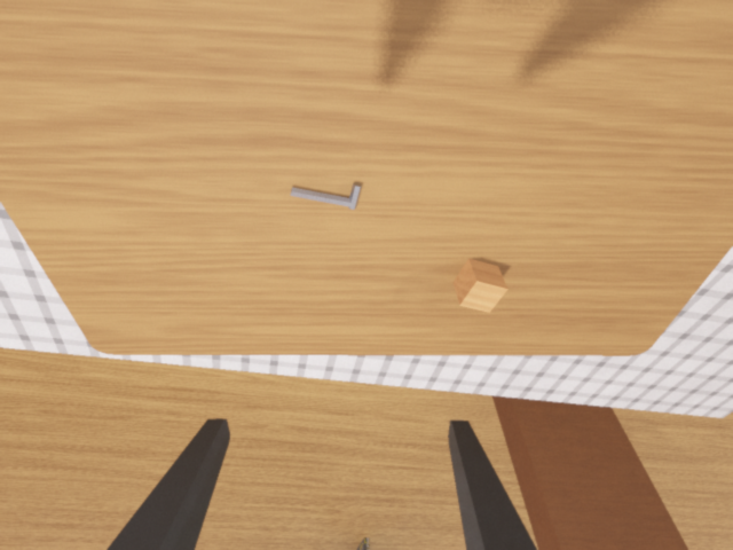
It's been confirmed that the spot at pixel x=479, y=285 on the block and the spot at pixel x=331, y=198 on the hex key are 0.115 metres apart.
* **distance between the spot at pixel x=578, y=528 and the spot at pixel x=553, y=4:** 1.2 metres
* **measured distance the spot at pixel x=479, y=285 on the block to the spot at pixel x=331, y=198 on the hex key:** 0.115 metres
